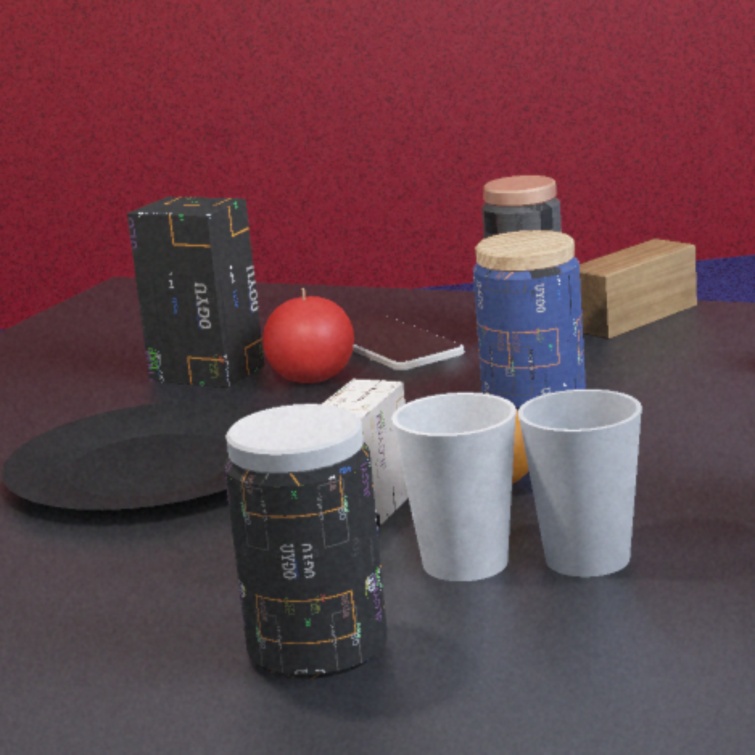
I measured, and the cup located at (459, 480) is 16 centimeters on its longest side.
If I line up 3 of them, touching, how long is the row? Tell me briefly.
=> That comes to 48 centimeters.
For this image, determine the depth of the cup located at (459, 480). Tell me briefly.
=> The depth is 138.3 centimeters.
